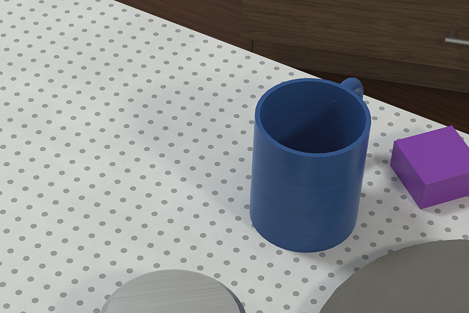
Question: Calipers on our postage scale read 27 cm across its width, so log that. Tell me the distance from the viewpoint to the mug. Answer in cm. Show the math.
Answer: Actual size ≈ 6.8 cm
Edge pixels: (252, 160), (364, 167)
Apparent size = √((364 - 252)² + (167 - 160)²) = 112 px
Focal length ≈ 1200 px
Distance from the camera = focal length · actual size / apparent size = 1200 · 6.8 / 112 = 72.9 cm
